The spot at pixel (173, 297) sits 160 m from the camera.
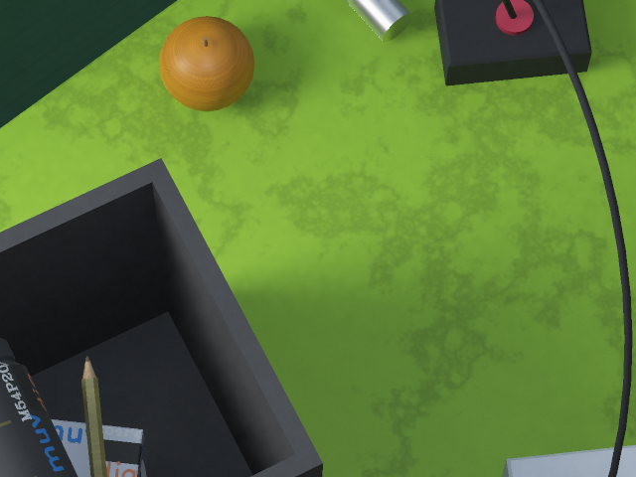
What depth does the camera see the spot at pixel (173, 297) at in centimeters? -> That 160 m doesn't fit this picture. I'd estimate 165 centimetres.
